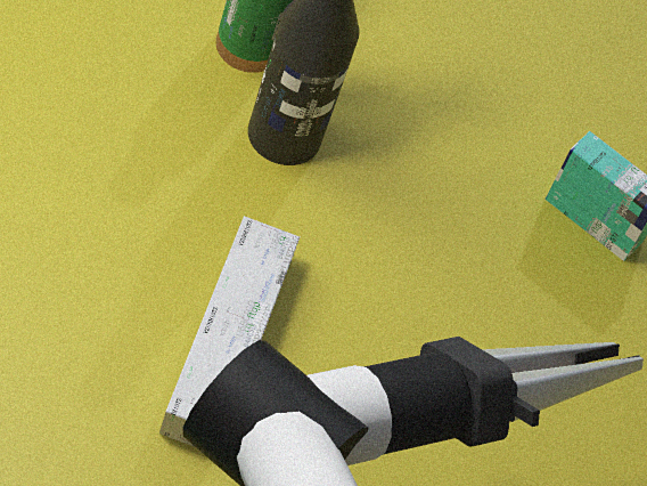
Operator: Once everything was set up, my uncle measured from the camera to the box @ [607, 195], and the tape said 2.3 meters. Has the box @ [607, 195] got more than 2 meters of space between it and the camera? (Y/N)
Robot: Y
